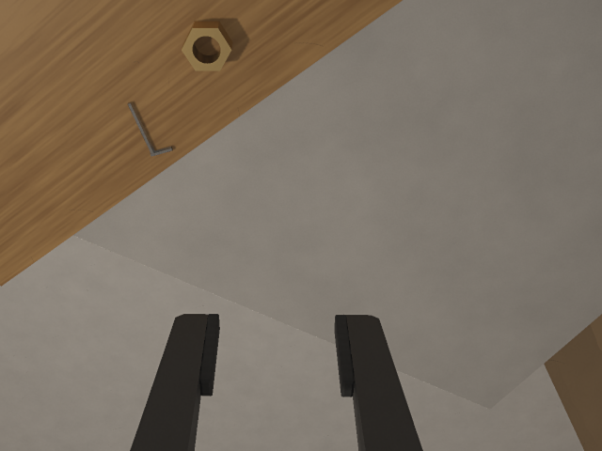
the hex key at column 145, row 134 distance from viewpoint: 416 millimetres.
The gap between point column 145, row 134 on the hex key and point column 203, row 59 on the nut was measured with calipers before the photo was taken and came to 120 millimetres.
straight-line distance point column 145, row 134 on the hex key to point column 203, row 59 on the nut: 120 millimetres.
